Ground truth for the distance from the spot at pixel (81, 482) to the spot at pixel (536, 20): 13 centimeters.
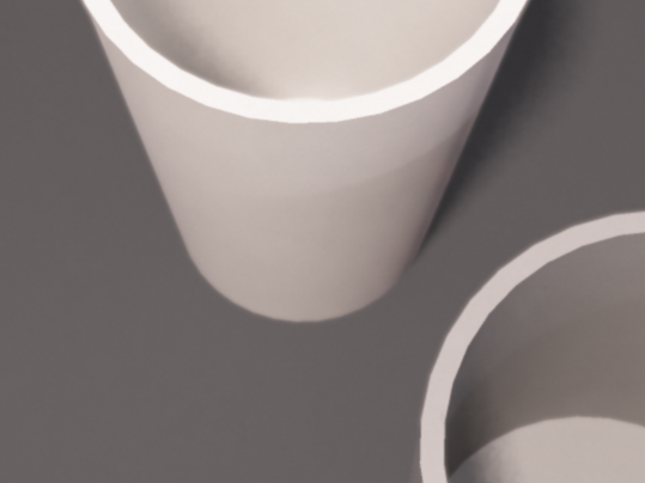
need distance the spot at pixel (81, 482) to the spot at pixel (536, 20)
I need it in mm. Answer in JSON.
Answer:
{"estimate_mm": 130}
